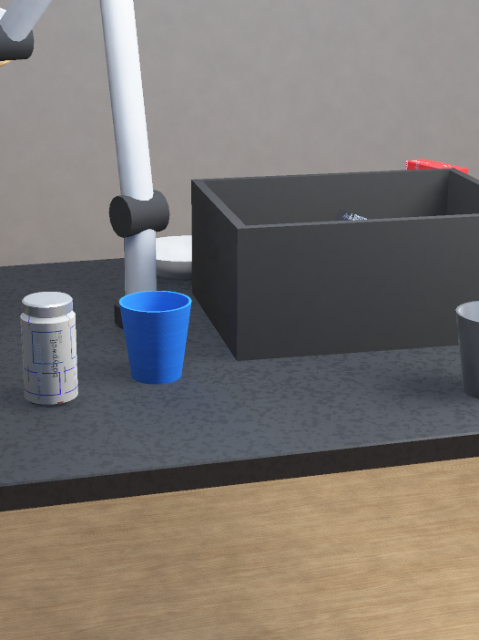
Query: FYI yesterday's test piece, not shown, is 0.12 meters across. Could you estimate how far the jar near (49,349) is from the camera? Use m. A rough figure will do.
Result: 1.4 meters
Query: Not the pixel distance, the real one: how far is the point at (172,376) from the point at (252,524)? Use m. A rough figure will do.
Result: 1.3 meters
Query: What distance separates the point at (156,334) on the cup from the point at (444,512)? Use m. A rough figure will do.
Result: 1.5 meters
